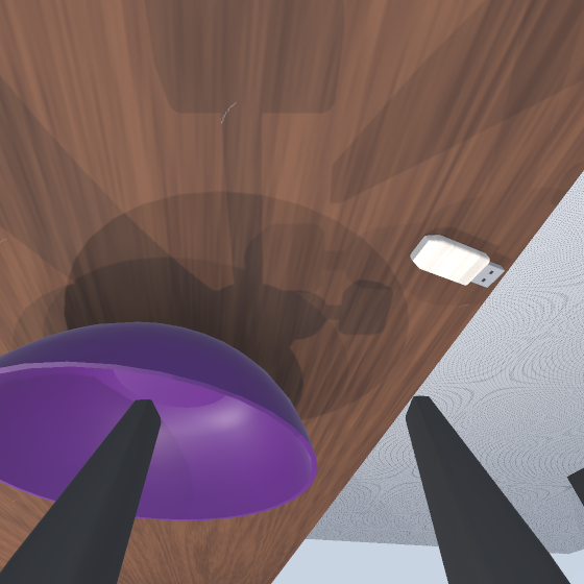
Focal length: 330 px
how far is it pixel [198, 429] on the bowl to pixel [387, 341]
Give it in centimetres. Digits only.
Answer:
16.3
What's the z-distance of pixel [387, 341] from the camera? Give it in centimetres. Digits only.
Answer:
20.9
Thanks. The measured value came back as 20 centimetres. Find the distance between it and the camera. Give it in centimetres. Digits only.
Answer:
20
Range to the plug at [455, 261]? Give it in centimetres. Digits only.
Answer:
15.2
